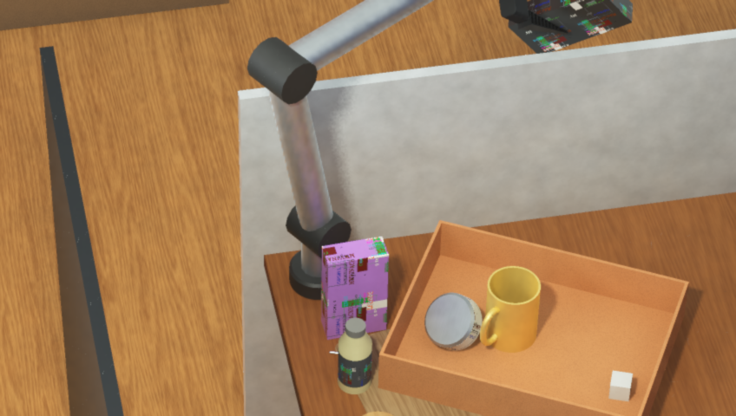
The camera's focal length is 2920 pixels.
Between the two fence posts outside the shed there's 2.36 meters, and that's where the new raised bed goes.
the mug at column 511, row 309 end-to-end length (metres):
0.13
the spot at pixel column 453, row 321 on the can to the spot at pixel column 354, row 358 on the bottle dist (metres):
0.18
